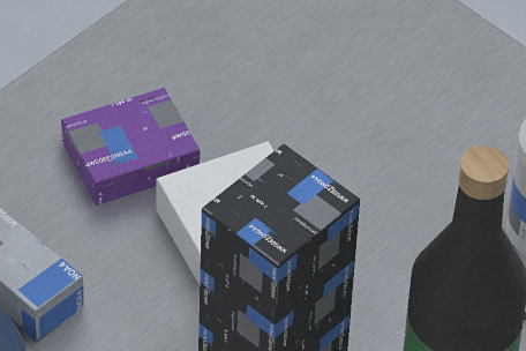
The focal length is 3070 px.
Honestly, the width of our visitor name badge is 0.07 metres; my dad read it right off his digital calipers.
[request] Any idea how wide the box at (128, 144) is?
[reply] ~0.09 metres
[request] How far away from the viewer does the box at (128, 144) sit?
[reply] ~2.28 metres
